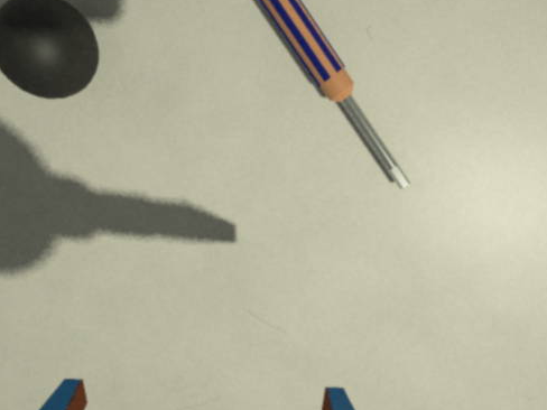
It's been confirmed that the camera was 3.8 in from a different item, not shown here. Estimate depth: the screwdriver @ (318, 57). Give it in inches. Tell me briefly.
Approximately 6.2 in.
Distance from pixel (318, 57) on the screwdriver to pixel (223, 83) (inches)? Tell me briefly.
I get 1.7 in.
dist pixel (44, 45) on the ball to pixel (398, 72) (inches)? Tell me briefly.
It comes to 5.4 in.
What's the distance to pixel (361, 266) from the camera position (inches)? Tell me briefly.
That's 7.5 in.
